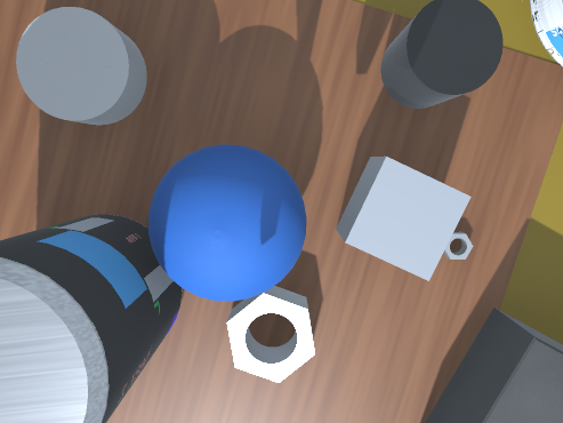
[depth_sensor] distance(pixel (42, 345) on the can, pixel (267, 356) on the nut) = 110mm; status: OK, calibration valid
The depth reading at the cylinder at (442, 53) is 168mm.
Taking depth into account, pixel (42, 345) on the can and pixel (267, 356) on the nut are 110mm apart.
